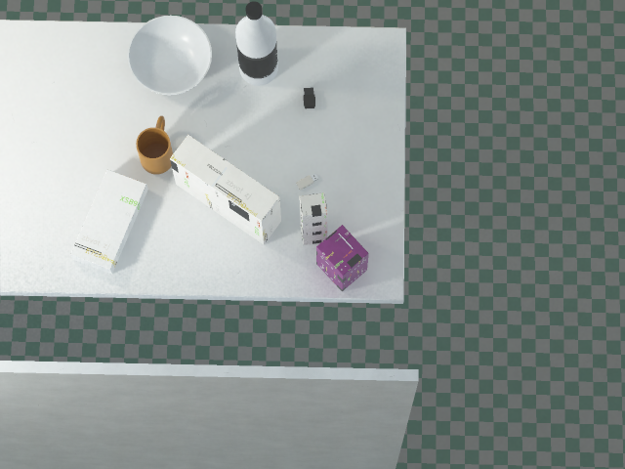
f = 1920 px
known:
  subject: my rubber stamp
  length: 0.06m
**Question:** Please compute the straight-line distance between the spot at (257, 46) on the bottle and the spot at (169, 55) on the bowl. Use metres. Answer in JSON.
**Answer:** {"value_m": 0.27}

